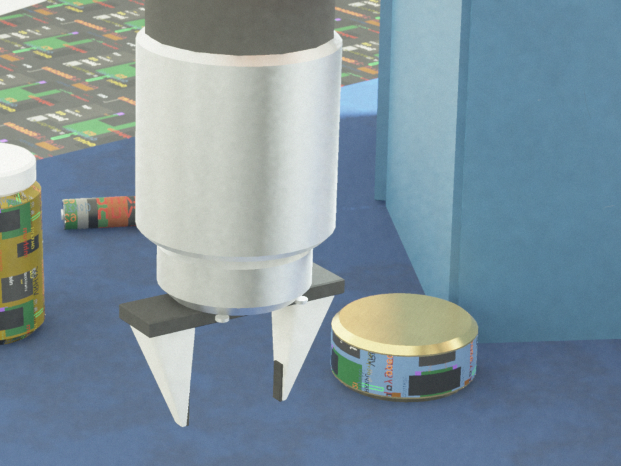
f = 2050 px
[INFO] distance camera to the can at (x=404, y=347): 45.3 inches
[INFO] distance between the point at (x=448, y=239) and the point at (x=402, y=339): 3.7 inches
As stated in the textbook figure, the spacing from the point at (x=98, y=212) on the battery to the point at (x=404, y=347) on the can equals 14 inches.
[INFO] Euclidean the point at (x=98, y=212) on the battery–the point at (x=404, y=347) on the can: 14 inches
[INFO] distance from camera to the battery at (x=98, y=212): 59.6 inches
